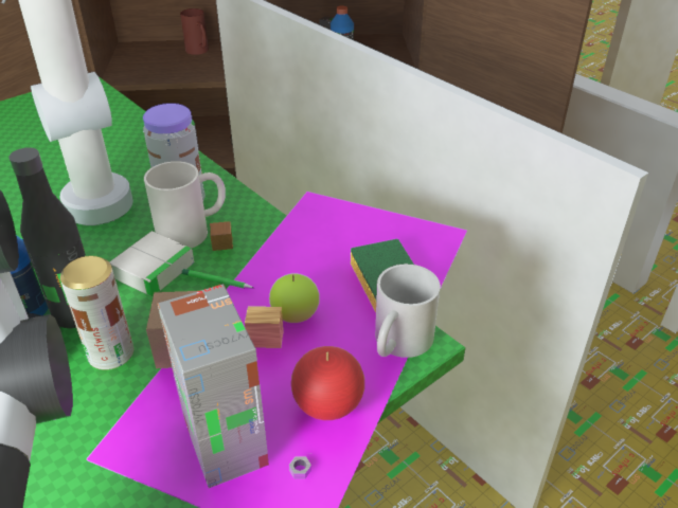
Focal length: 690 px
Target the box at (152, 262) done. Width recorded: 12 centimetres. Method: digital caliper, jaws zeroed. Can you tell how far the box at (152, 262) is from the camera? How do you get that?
True size ≈ 12.0 cm (given)
Edges: (125, 283), (178, 242)
Apparent size = √((178 − 125)² + (283 − 242)²) = 67 px
Depth = focal length × true size ÷ apparent size = 690 × 12.0 ÷ 67 = 123.6 cm
